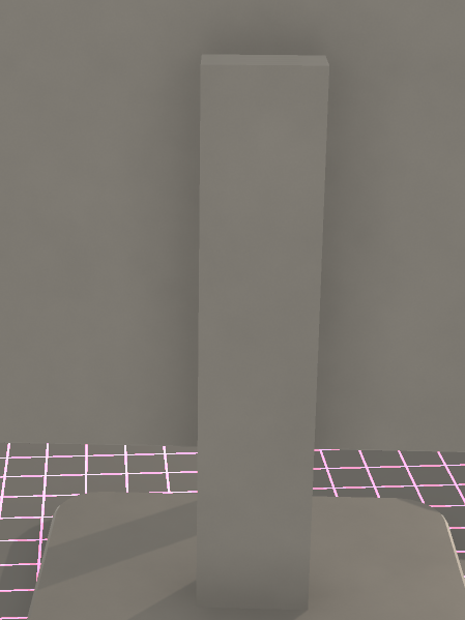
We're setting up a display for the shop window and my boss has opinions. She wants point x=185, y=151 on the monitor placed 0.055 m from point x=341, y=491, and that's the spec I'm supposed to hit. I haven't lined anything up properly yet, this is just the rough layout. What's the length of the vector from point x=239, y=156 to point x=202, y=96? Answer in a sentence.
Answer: Measured point to point, point x=239, y=156 and point x=202, y=96 are 0.031 m apart.
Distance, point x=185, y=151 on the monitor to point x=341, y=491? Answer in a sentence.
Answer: The distance from point x=185, y=151 on the monitor to point x=341, y=491 is 0.275 m.
